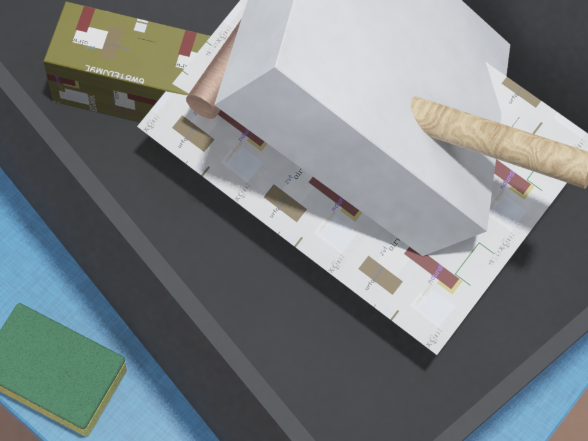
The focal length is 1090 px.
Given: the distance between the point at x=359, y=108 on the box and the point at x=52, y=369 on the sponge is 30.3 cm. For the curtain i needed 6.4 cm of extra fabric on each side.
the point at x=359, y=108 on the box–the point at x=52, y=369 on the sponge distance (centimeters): 30.3
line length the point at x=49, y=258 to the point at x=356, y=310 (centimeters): 25.4
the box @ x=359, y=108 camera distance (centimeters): 74.5
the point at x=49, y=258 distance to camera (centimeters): 88.8
